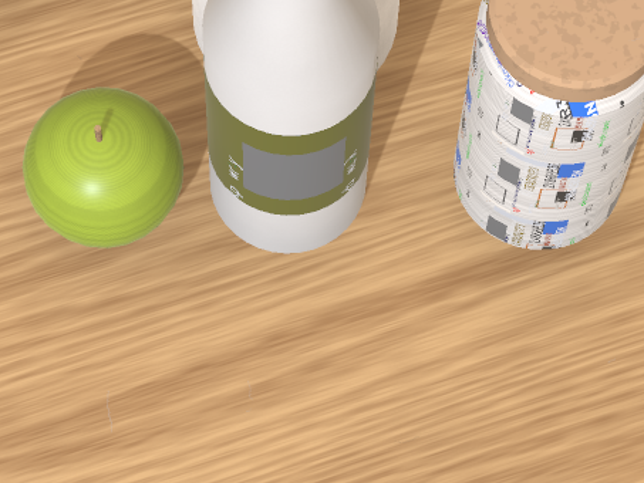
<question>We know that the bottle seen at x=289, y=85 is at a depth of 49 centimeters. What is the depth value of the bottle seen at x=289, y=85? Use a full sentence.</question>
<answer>The bottle seen at x=289, y=85 is at a depth of 49 centimeters.</answer>
